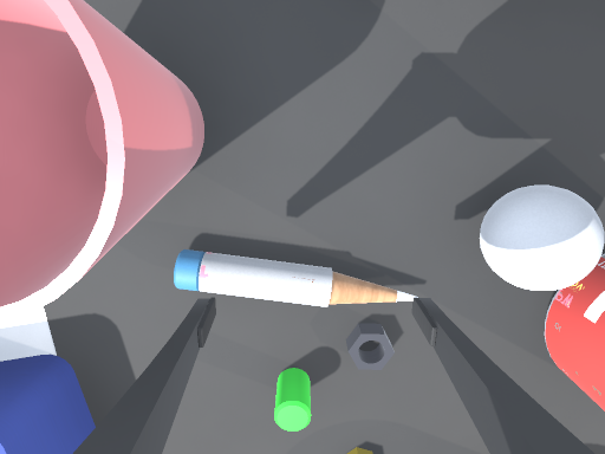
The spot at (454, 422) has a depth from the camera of 0.205 meters.
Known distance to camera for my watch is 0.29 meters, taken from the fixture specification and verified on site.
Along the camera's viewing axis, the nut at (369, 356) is 0.189 meters out.
